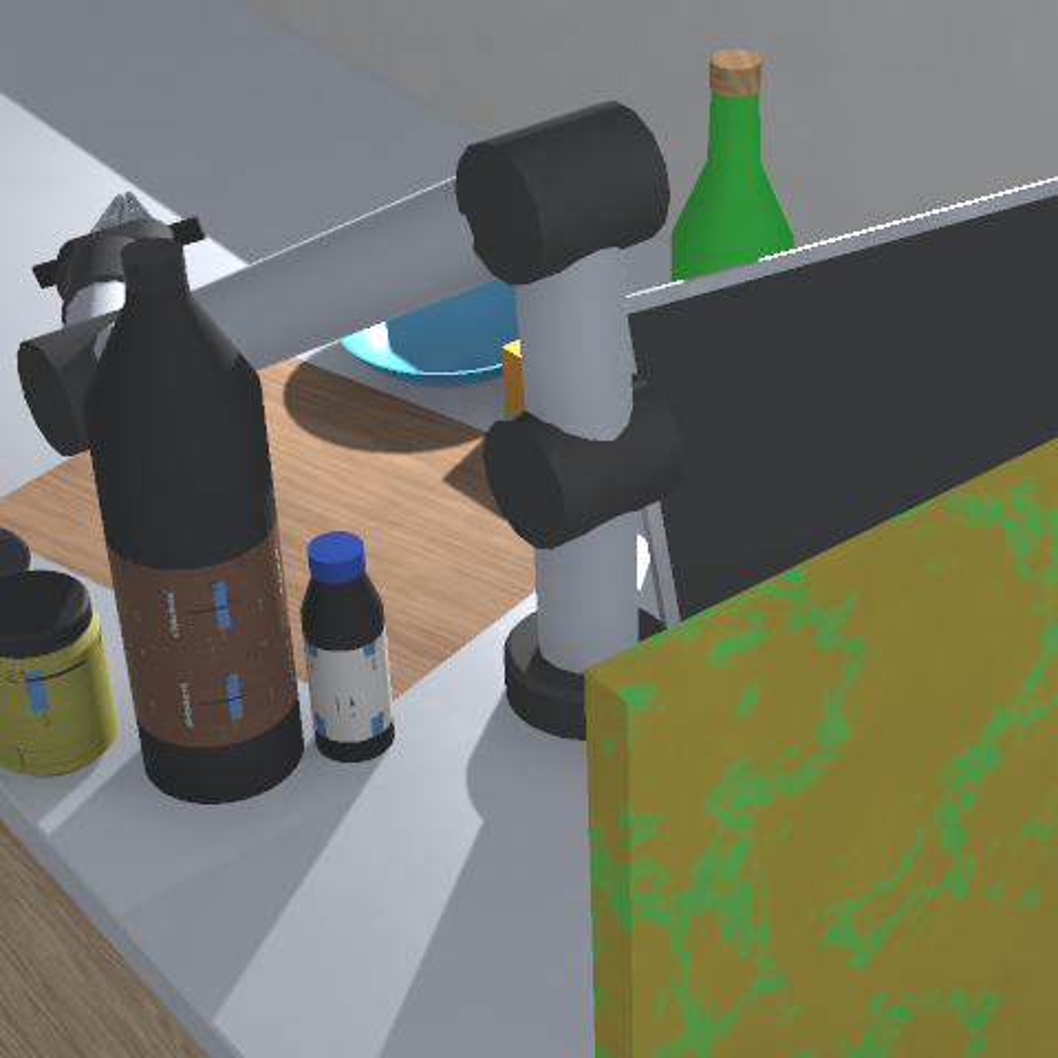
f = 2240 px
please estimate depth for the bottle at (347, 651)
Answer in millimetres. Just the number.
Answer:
1200
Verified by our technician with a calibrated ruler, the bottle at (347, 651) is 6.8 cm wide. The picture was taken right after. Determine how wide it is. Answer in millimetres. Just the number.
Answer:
68
